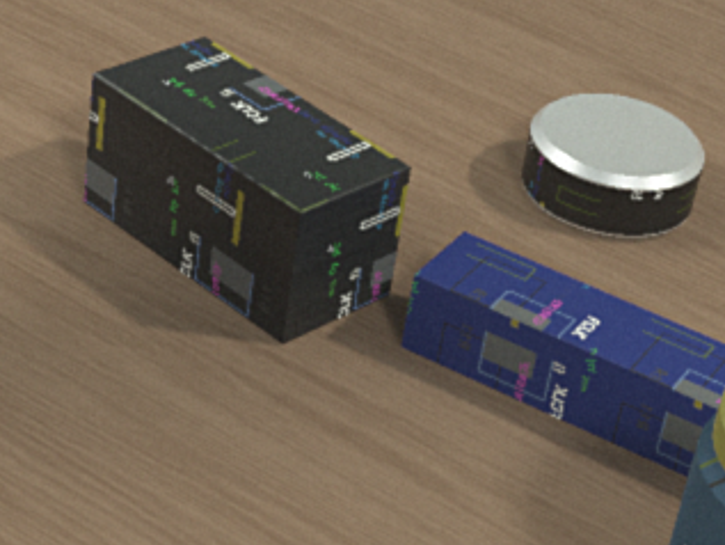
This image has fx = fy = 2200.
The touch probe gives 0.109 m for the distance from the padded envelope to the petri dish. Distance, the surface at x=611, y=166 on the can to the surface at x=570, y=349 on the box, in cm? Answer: About 15.6 cm.
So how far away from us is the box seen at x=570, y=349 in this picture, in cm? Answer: About 89.6 cm.
